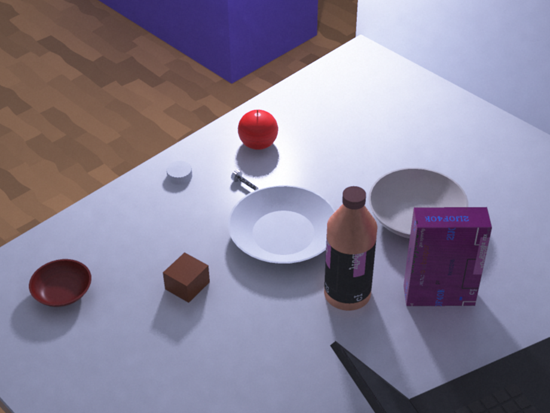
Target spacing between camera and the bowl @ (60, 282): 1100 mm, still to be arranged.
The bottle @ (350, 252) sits 1205 mm from the camera.
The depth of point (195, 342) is 1248 mm.
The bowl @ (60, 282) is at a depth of 1321 mm.
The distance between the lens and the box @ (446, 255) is 1219 mm.
